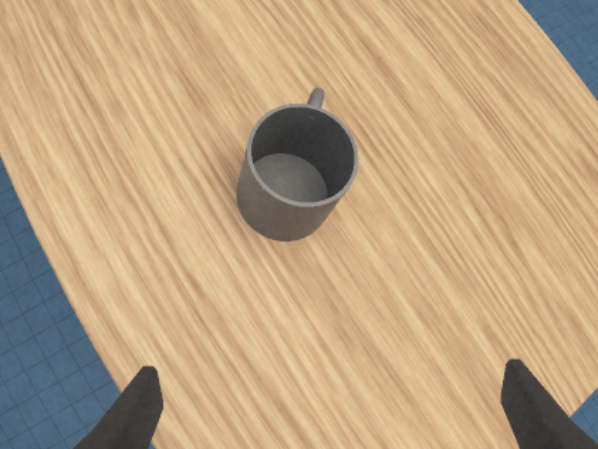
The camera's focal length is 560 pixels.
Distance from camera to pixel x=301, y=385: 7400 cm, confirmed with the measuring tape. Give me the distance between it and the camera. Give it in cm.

Roughly 43.2 cm. The 7400 cm figure must have the wrong number or unit.

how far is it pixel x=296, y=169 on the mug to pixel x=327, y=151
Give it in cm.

about 4.3 cm

